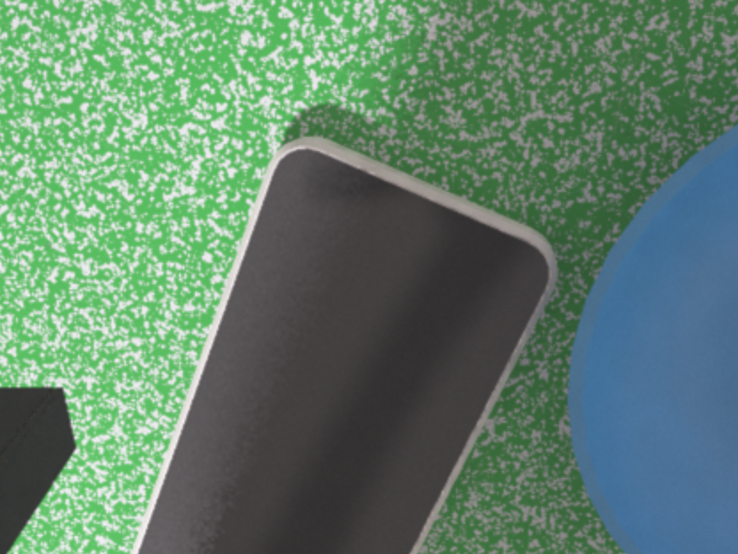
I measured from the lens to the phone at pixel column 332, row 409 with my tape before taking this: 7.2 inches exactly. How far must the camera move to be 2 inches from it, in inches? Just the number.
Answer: 5.2
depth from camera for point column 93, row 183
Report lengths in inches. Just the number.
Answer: 7.3
